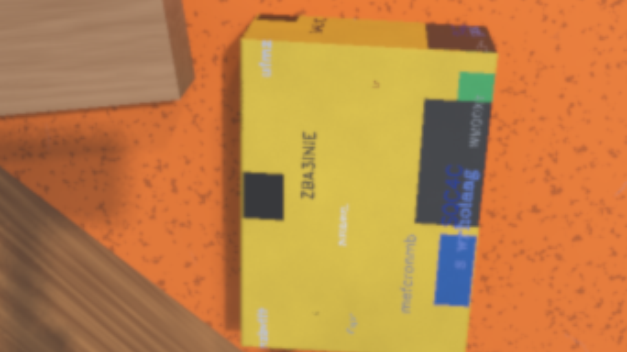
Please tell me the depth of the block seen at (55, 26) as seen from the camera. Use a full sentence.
The distance from the camera to the block seen at (55, 26) is 13.8 inches.

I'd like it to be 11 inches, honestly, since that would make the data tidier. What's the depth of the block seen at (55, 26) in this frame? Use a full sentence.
The scene depth at the block seen at (55, 26) is 13.8 inches.

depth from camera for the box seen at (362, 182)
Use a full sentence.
In camera coordinates, the box seen at (362, 182) has a depth of 13.6 inches.

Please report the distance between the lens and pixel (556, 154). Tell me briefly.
The depth of pixel (556, 154) is 15.1 inches.

